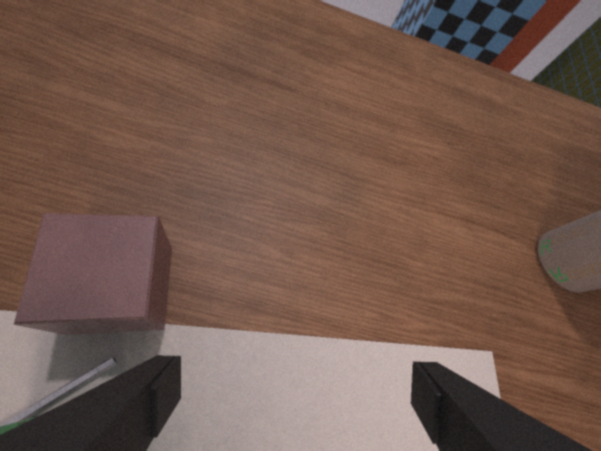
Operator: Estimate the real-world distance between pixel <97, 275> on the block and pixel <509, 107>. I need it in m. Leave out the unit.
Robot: 0.494
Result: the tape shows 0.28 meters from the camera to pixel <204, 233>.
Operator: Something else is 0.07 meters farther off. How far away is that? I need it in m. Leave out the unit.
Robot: 0.35
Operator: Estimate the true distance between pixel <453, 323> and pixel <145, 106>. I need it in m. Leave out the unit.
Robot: 0.367
